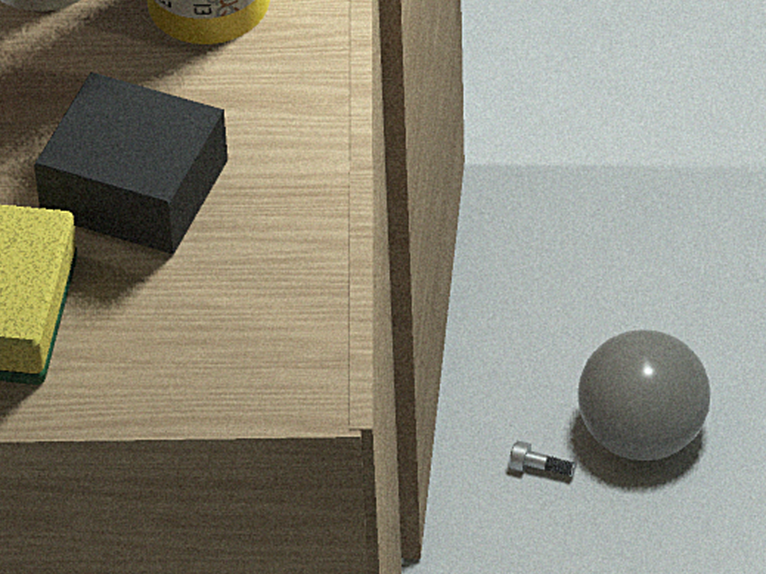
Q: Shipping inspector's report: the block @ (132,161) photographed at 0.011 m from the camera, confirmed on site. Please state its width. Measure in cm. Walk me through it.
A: 0.011 m can't be right, so I'll go by the picture.
Distance ≈ 170.0 cm
Edges: (50, 137), (211, 186)
Apparent span = √((211 - 50)² + (186 - 137)²) = 168 px
Focal length ≈ 4390 px
Actual span = distance · apparent span / focal length = 170.0 · 168 / 4390 = 6.5 cm
